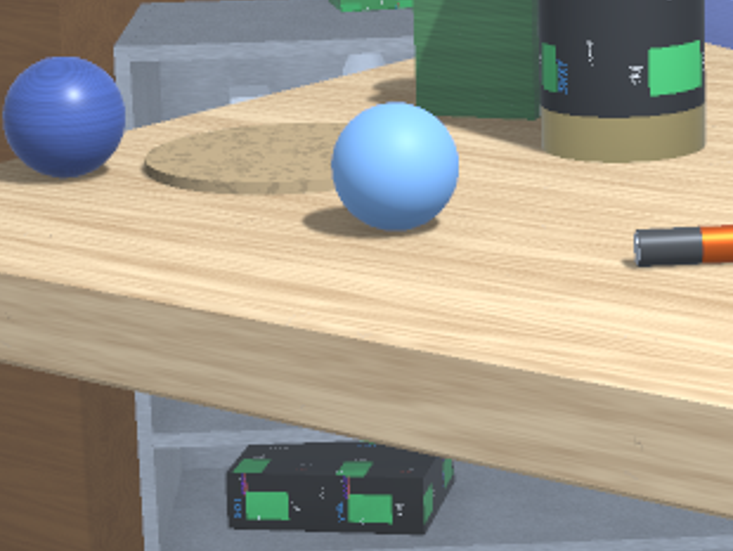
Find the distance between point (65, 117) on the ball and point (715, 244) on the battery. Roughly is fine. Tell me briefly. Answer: Estimated: 9 inches.
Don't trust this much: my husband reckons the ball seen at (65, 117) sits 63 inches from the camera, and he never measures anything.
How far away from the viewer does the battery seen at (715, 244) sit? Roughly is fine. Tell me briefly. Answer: Close to 28 inches.
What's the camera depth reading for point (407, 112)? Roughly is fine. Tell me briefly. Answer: Point (407, 112) sits about 30 inches away.
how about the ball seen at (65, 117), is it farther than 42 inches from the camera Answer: no
